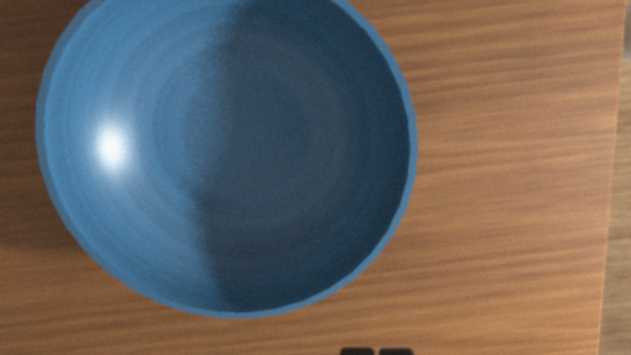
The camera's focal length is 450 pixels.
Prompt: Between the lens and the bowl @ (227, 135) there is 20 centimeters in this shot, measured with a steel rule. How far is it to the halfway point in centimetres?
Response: 10

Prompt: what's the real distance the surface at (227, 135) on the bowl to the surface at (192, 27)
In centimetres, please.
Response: 4.8

